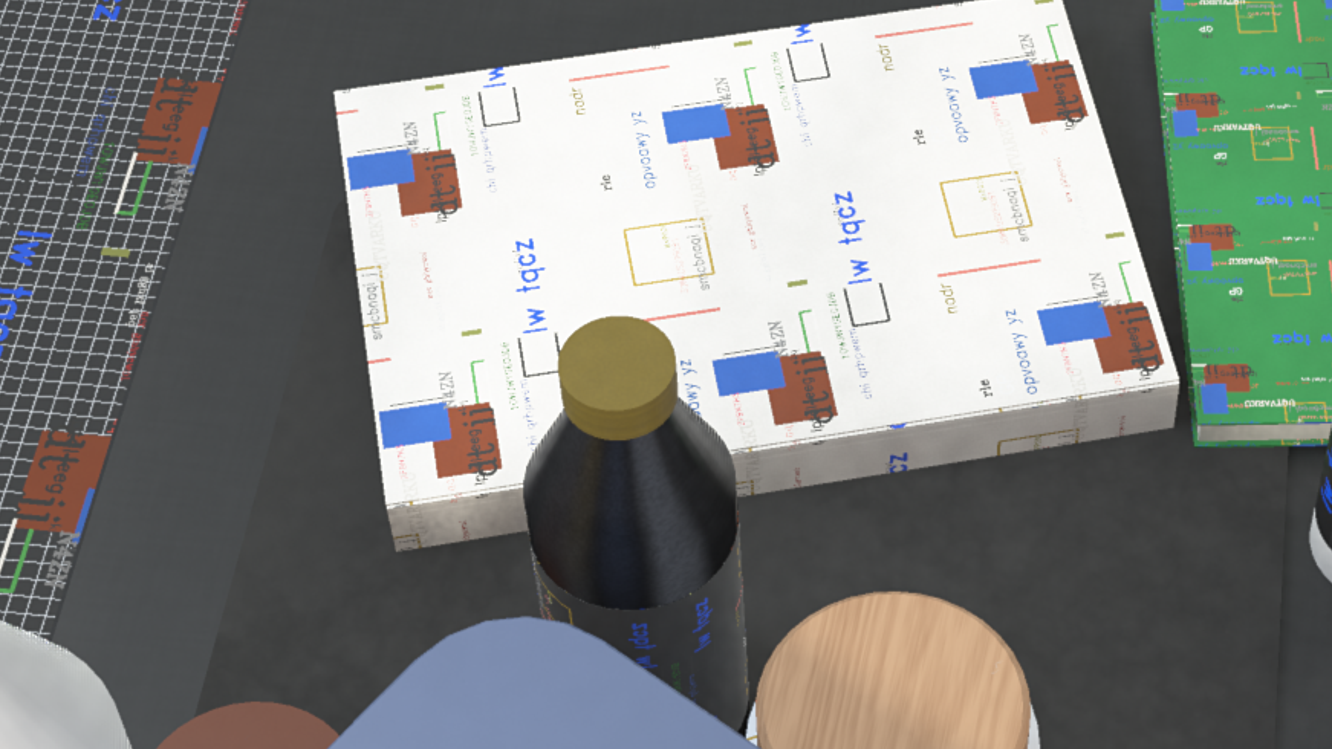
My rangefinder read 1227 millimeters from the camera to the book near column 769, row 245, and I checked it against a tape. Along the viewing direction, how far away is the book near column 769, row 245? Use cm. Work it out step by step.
Depth = 122.7 cm (from the question)
There's nothing to calculate: the depth is 122.7 cm.
